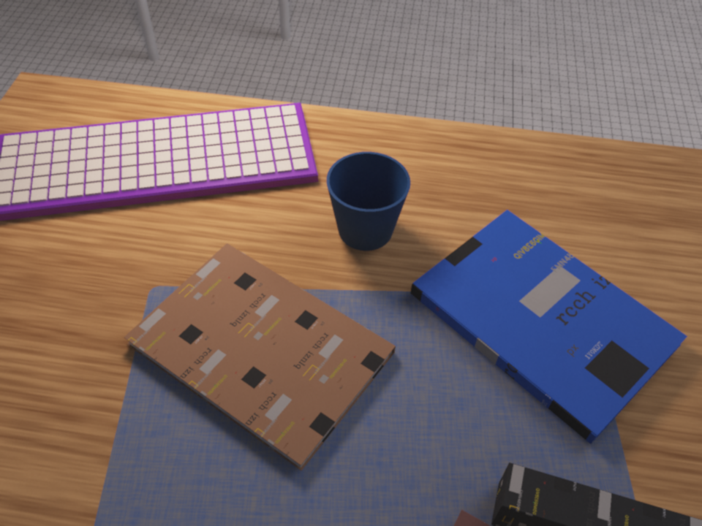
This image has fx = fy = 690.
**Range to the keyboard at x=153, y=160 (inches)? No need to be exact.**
31

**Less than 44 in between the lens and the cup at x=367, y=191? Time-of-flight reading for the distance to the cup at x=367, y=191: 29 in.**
yes

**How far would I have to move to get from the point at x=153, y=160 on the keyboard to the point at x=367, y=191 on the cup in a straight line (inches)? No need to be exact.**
10

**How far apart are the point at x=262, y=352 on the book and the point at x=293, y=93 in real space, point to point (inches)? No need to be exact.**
52

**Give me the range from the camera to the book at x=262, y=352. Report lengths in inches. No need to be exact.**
25

